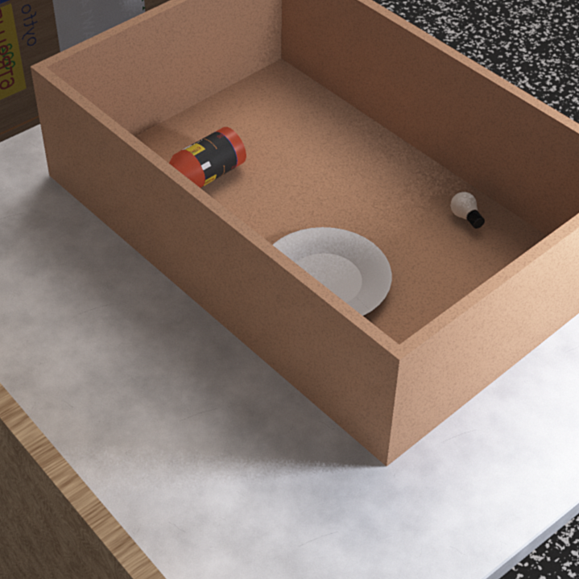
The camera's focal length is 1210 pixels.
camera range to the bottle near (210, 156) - 1.5 metres
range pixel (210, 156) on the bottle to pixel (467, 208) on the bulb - 0.3 metres
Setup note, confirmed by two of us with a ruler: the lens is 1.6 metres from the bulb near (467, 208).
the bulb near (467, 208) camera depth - 1.6 metres
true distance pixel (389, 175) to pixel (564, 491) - 0.5 metres
